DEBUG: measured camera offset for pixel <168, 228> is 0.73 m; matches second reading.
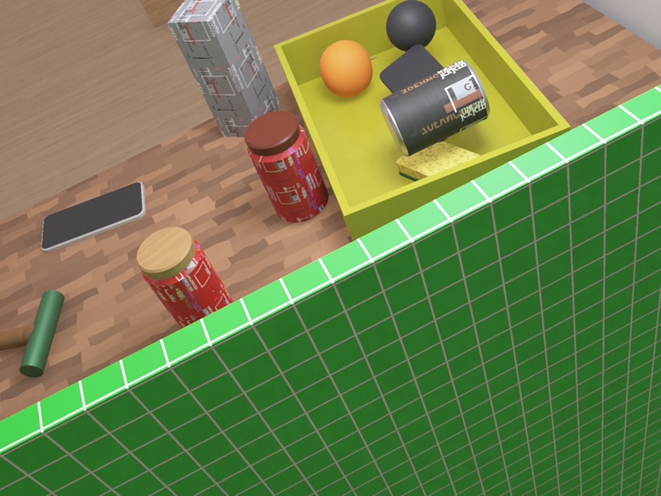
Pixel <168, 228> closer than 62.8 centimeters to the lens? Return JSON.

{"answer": false}

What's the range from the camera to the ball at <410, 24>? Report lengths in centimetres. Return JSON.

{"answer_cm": 91.5}

